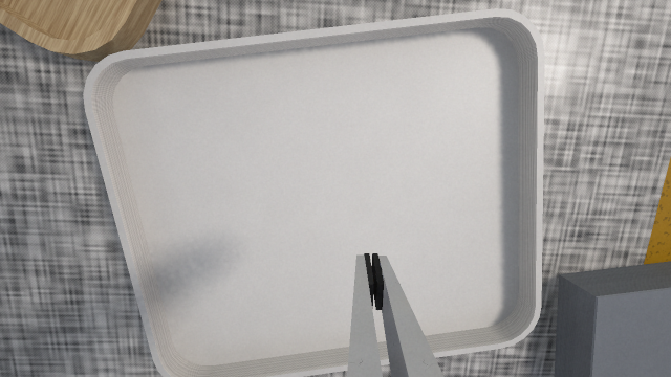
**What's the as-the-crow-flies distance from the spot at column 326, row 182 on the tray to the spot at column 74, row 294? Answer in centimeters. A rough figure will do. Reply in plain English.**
The vector from the spot at column 326, row 182 on the tray to the spot at column 74, row 294 has a length of 19 cm.

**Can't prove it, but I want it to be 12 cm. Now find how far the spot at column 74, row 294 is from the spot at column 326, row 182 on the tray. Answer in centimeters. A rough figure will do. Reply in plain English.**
A straight line from the spot at column 326, row 182 on the tray to the spot at column 74, row 294 would be 19 cm long.

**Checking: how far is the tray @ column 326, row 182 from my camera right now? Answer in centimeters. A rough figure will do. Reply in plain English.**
The tray @ column 326, row 182 sits 20 cm from the camera.

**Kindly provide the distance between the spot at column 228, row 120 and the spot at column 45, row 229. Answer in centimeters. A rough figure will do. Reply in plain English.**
A straight line from the spot at column 228, row 120 to the spot at column 45, row 229 would be 14 cm long.

